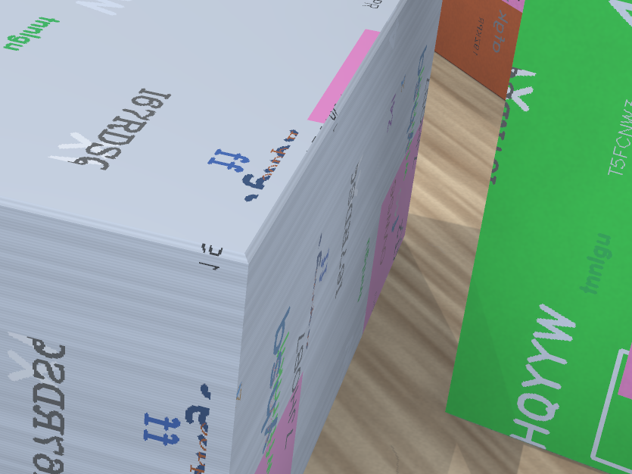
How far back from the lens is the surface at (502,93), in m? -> About 0.363 meters.
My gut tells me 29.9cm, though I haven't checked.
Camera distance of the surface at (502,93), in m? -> I'd say 0.363 meters.
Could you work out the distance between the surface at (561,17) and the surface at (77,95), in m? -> Close to 0.074 meters.
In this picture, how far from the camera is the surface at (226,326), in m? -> I'd estimate 0.157 meters.
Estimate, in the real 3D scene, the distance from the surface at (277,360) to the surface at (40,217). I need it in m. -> roughly 0.042 meters
